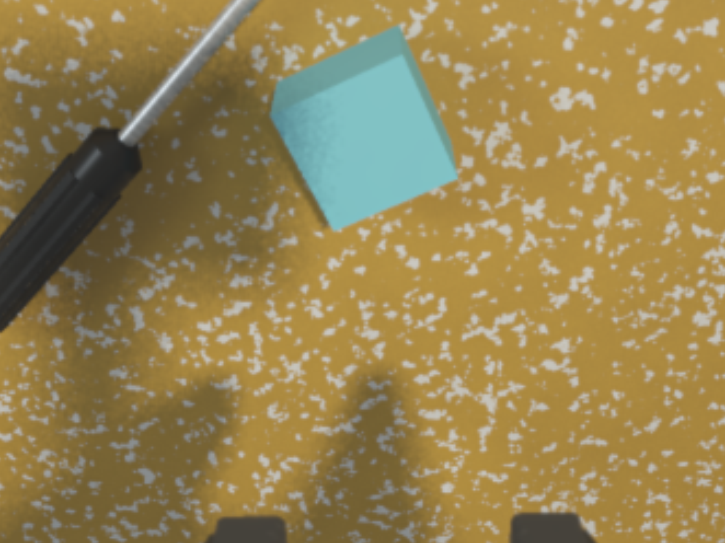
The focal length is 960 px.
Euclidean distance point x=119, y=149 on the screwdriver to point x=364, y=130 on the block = 5cm
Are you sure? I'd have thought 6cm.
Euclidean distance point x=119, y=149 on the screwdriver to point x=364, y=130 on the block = 5cm
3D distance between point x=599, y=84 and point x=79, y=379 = 13cm
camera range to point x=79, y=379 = 21cm
